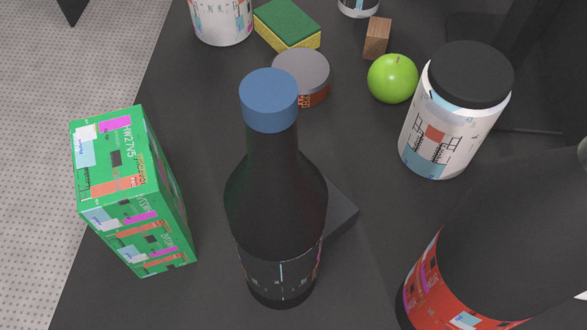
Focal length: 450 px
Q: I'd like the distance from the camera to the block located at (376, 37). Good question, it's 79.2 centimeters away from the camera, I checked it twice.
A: 79.2 centimeters.
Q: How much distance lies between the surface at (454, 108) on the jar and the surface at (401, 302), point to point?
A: 25.3 centimeters.
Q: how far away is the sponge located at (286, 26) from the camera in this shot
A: 81.6 centimeters.
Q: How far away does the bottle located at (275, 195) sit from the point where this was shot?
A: 36.3 centimeters.
